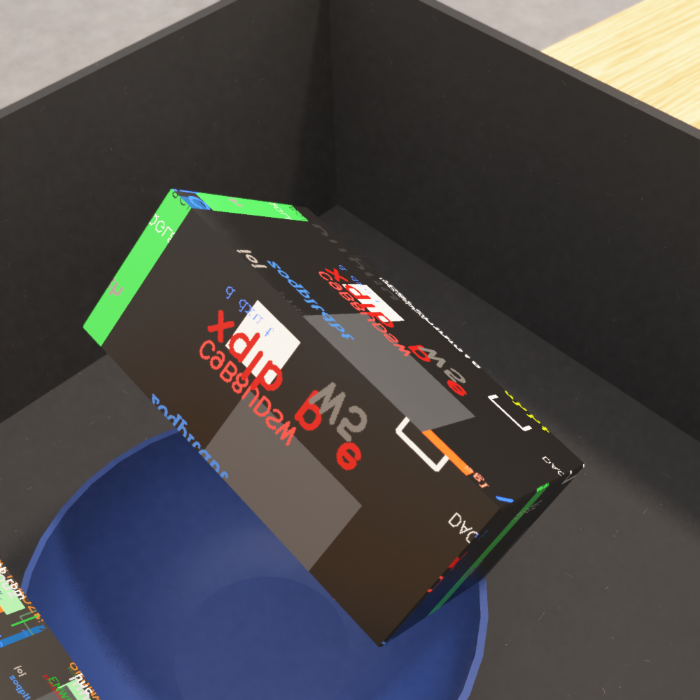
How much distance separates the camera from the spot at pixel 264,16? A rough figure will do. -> 55 cm.
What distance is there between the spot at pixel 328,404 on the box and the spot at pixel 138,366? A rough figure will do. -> 8 cm.
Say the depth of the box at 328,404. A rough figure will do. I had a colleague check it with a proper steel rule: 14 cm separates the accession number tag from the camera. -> 36 cm.
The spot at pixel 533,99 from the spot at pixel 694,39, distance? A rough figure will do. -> 36 cm.
